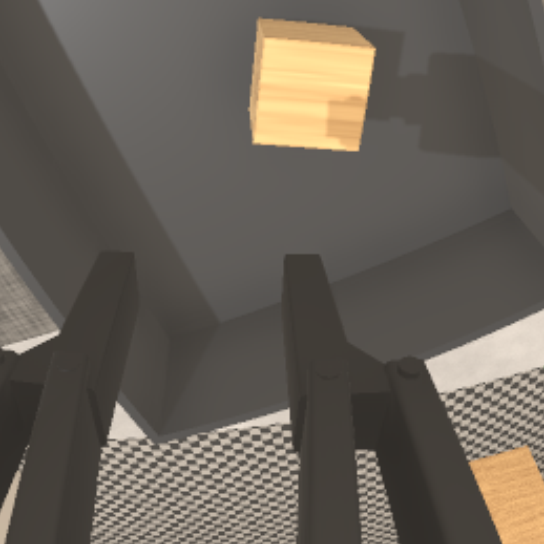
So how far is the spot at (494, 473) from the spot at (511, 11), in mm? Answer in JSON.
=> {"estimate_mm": 1920}
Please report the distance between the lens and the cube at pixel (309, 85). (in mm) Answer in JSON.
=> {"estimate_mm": 245}
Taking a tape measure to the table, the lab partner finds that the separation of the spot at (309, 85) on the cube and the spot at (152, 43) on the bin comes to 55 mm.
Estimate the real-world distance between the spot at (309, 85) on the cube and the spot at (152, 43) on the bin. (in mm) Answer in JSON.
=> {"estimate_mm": 55}
